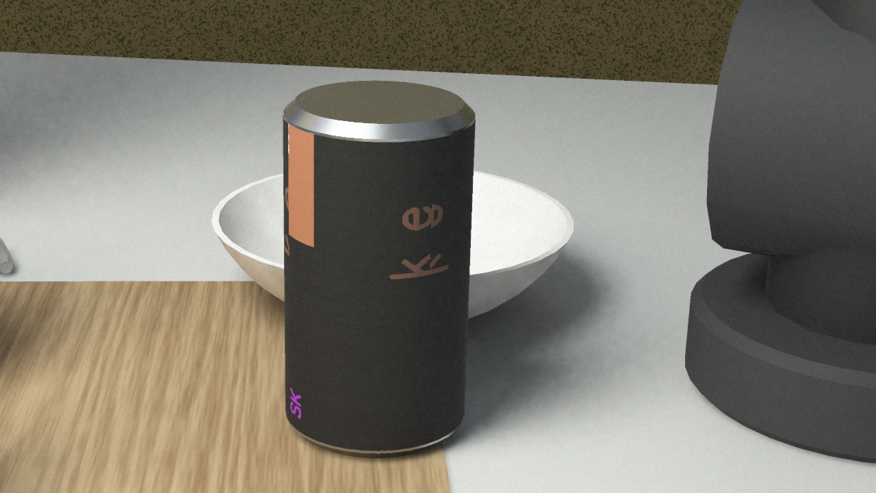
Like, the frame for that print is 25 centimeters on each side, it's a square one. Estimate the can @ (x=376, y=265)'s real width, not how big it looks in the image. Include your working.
Distance: about 51.5 cm
Edges: (284, 269), (469, 269)
Span in pixels = 469 - 284 = 185 px
Focal length: about 1480 px
True span = distance * span in pixels / focal length = 51.5 * 185 / 1480 = 6.4 cm
